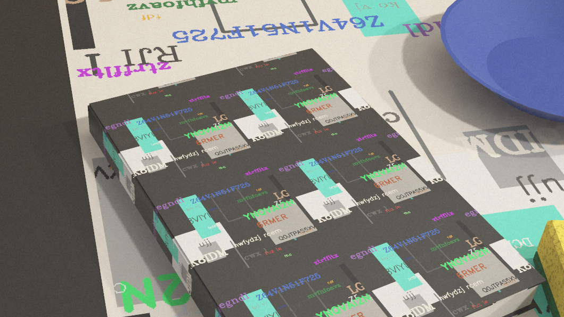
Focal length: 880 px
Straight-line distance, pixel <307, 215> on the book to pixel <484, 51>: 0.21 metres.
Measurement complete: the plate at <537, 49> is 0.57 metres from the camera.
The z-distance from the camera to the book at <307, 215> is 0.41 metres.
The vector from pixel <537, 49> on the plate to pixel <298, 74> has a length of 0.17 metres.
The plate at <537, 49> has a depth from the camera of 0.57 metres.
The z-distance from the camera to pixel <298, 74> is 0.5 metres.
